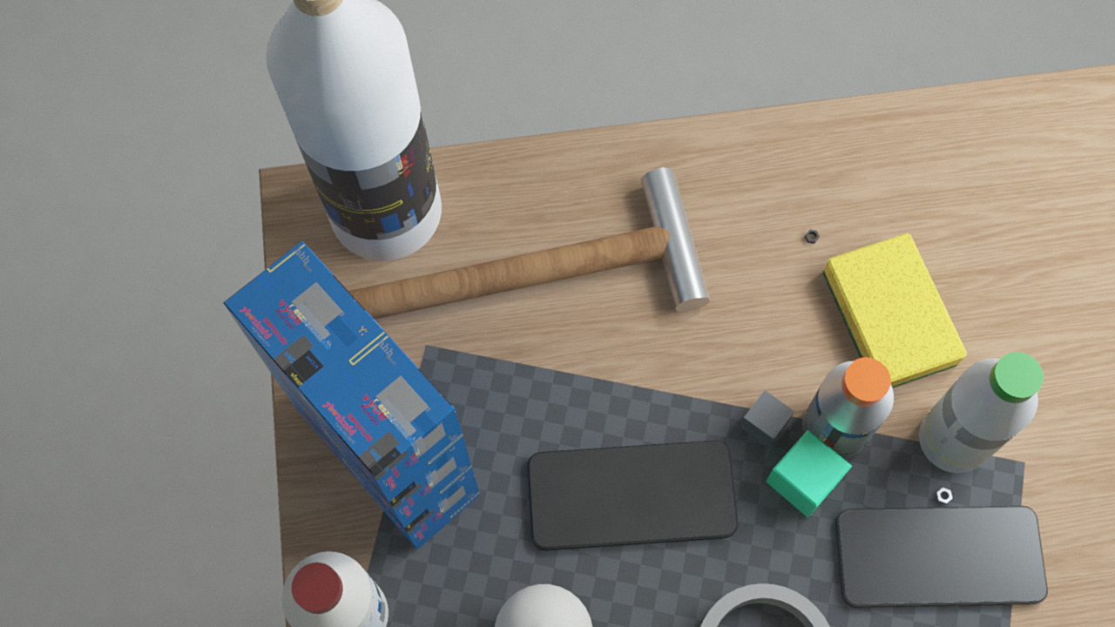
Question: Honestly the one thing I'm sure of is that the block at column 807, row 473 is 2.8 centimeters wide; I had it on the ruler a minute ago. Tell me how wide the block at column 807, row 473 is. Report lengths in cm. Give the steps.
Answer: Actual size ≈ 2.8 cm, as given
There's nothing to calculate: the width is 2.8 cm.
